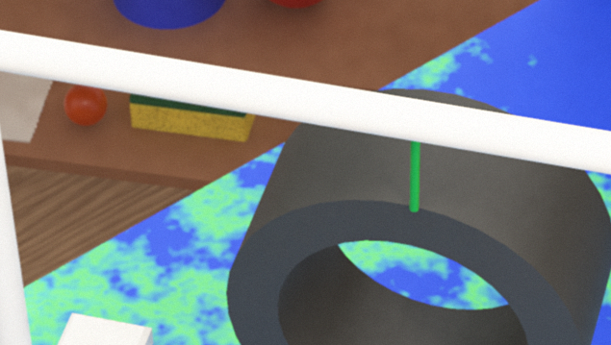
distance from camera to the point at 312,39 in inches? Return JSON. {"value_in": 84.6}
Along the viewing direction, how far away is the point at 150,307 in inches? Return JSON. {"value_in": 34.4}
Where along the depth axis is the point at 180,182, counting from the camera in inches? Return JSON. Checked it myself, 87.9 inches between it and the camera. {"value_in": 87.9}
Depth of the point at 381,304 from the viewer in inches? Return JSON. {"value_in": 29.6}
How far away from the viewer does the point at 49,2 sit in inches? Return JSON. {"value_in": 86.4}
